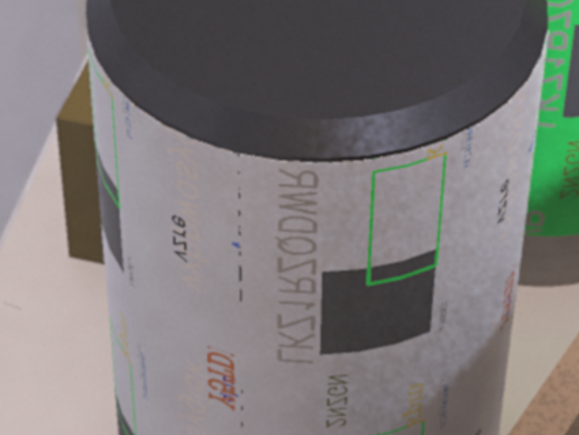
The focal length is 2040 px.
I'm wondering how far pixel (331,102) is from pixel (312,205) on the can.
It comes to 16 millimeters.

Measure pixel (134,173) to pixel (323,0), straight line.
I'd say 40 millimeters.

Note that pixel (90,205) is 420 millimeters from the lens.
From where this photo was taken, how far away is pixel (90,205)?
Based on your figure, 420 millimeters.

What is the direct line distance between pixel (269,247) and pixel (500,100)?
42 millimeters

